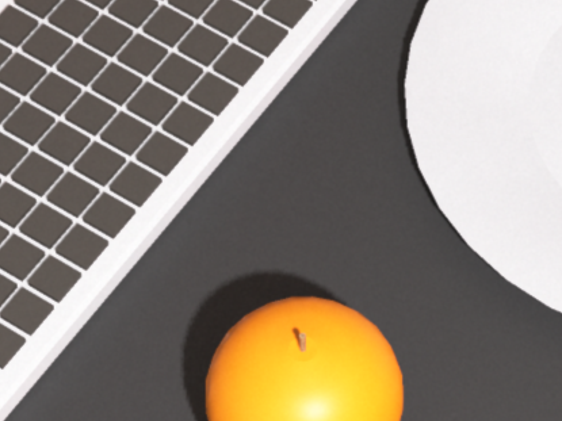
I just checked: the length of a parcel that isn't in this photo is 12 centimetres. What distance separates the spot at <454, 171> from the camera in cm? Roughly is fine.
About 116 centimetres from the camera.
